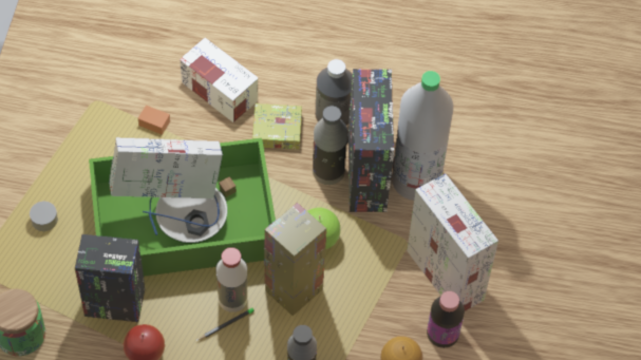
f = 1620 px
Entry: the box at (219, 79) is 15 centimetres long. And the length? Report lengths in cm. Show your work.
Real span = 15.0 cm (given)
There's nothing to calculate: the length is 15.0 cm.
